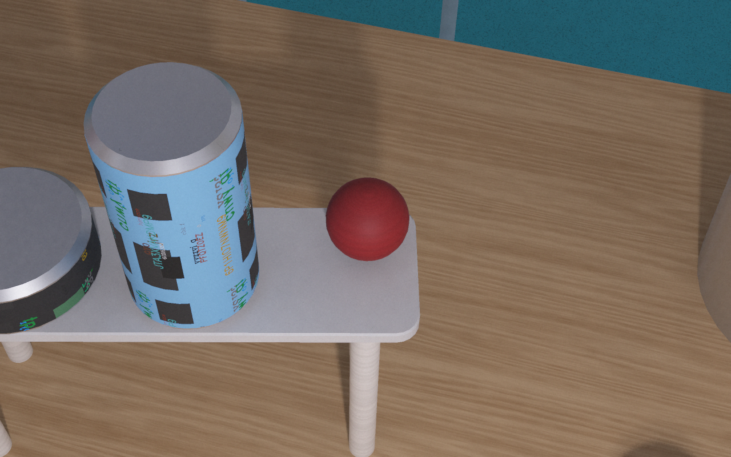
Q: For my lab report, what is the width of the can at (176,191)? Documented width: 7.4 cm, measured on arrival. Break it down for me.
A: True span = 7.4 cm, as given
Answer: 7.4 cm
